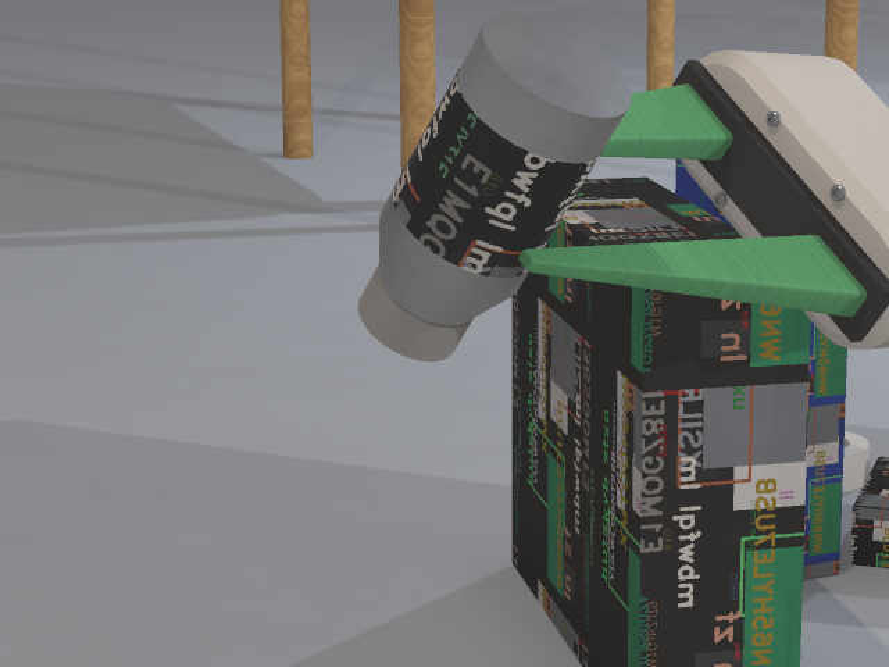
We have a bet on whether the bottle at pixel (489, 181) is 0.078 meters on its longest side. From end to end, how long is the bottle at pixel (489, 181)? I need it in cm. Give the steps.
Depth: about 58.7 cm
Opposite edges: (393, 350), (574, 33)
Size in the image = sqrt((574 - 393)^2 + (350 - 33)^2) = 365 px
Focal length: about 2200 px
True size = depth * size in the image / focal length = 58.7 * 365 / 2200 = 9.7 cm
